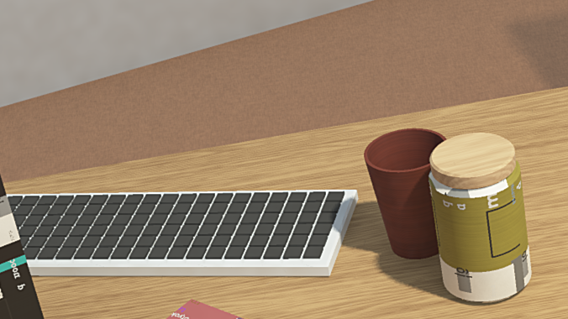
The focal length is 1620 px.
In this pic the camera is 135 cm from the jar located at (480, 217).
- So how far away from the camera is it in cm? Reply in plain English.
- The jar located at (480, 217) sits 135 cm from the camera.
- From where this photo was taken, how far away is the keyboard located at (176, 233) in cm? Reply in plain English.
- Seen from the camera, the keyboard located at (176, 233) lies at a depth of 155 cm.
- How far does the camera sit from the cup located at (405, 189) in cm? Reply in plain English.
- The distance between the lens and the cup located at (405, 189) is 143 cm.
